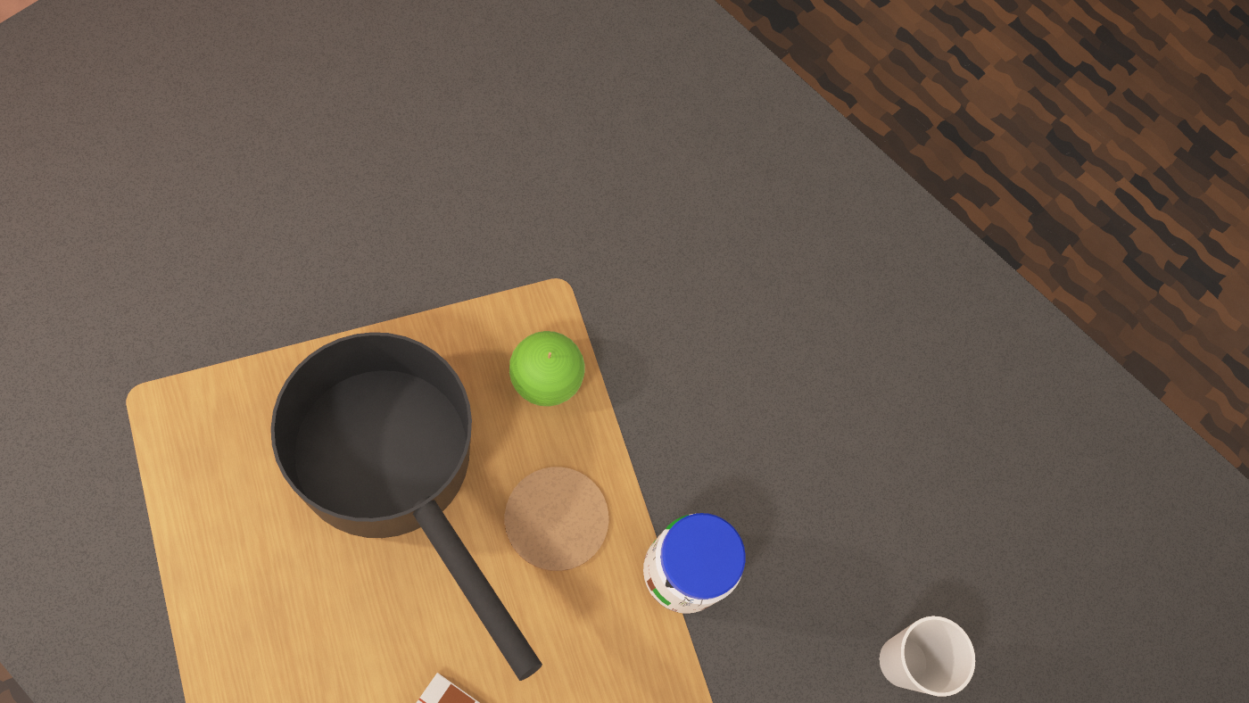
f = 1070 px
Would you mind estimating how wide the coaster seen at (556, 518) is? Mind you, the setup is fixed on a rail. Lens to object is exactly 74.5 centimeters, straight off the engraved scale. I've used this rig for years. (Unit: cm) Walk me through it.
Depth = 74.5 cm (from the question)
Edge pixels: (505, 518), (607, 518)
Size in pixels = 607 - 505 = 102 px
Physical size = depth * size in pixels / focal length = 74.5 * 102 / 1070 = 7.1 cm
